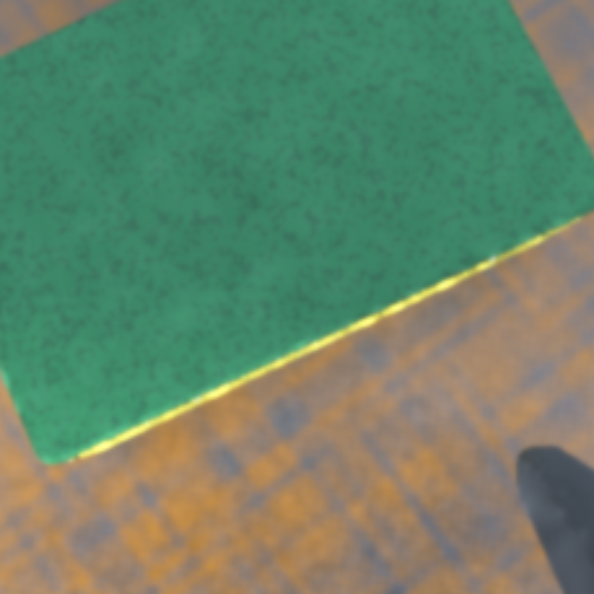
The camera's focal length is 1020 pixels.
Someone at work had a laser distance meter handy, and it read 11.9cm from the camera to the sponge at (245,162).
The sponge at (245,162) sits 11.9cm from the camera.
